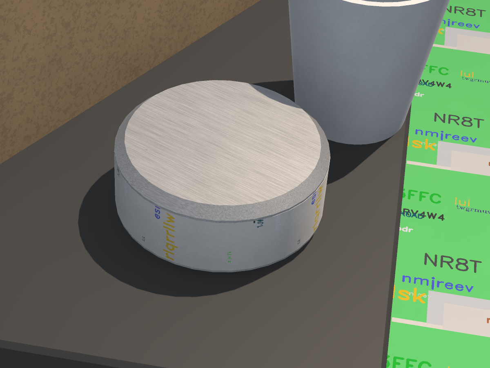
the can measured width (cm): 8.2
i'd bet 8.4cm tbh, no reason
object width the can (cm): 8.2
